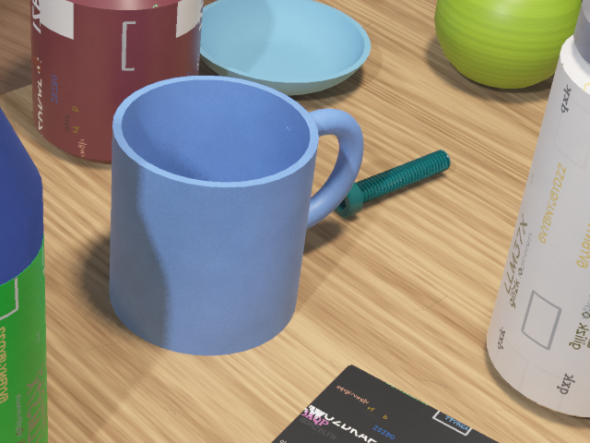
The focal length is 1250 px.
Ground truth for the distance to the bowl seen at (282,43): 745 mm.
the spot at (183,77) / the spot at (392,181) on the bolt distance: 137 mm
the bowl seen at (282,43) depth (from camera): 745 mm
